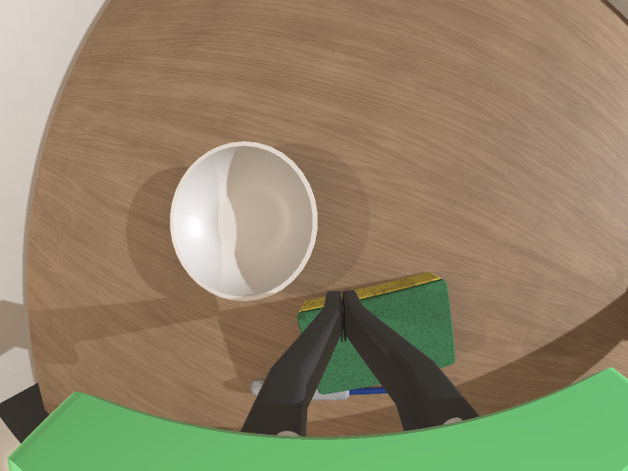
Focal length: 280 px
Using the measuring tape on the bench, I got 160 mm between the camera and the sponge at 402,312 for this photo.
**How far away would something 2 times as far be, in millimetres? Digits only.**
320

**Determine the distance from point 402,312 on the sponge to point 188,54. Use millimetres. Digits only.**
270

